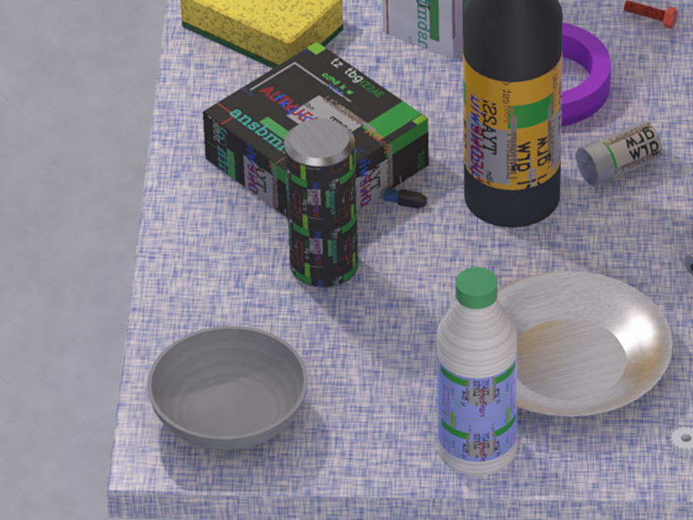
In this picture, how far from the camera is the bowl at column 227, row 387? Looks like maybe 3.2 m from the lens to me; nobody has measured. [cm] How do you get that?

Actual span: about 11.8 cm
Opposite edges: (147, 388), (306, 388)
Apparent span = 306 - 147 = 159 px
Focal length: about 4190 px
Distance from the camera = focal length * actual span / apparent span = 4190 * 11.8 / 159 = 311.0 cm
